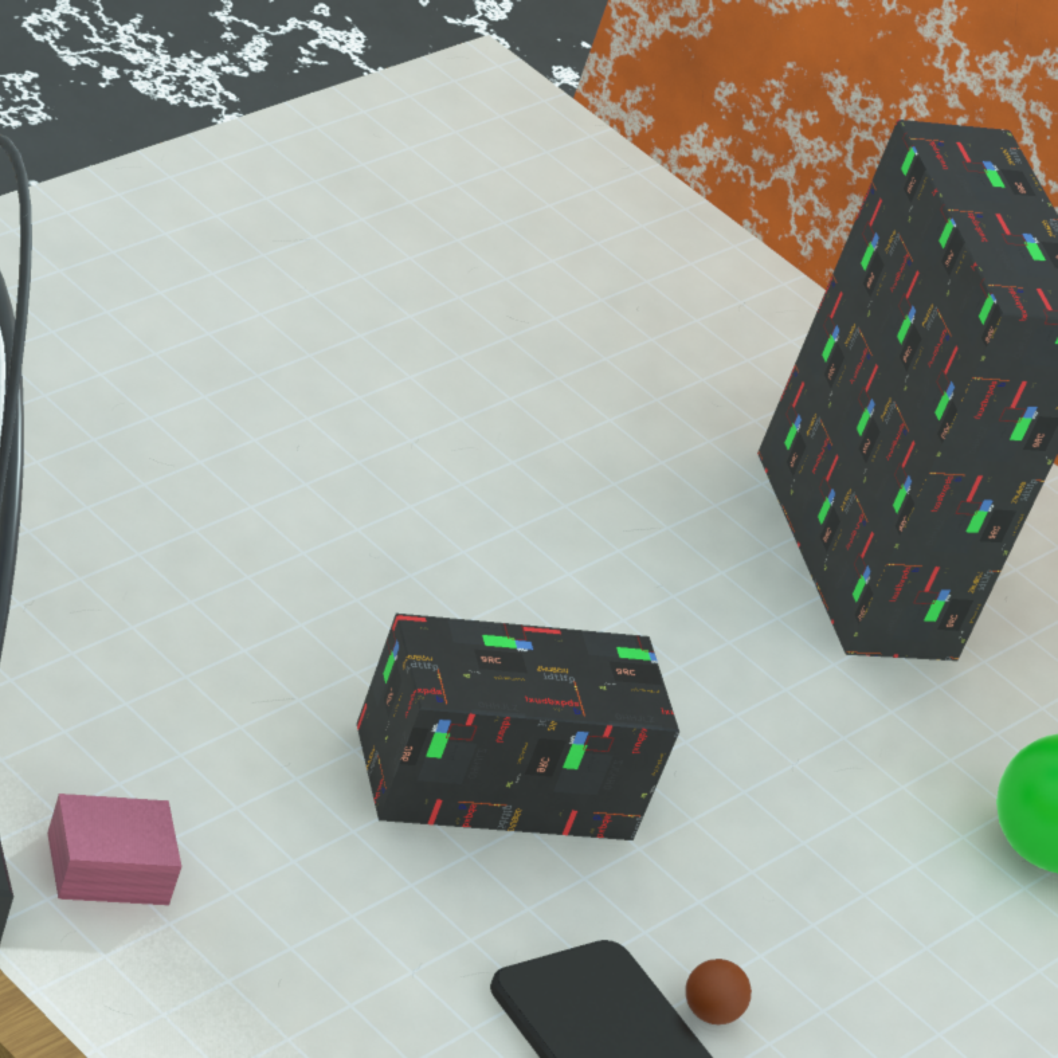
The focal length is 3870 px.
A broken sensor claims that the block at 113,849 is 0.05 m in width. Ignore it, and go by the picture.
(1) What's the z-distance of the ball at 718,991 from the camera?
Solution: 1.7 m.
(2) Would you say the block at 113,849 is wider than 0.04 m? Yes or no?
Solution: Yes.
